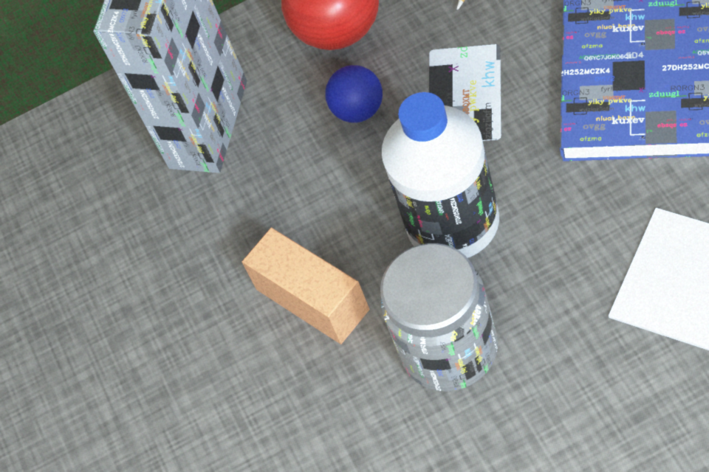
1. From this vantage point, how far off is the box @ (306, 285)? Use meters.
1.104
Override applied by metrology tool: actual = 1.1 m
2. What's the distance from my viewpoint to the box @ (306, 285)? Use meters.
1.1
